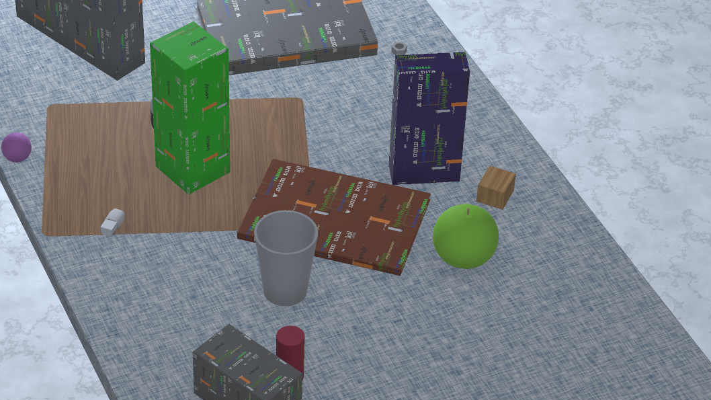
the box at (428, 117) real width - 10 centimeters
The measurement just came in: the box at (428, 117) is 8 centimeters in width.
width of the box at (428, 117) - 8 centimeters
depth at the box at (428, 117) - 222 centimeters
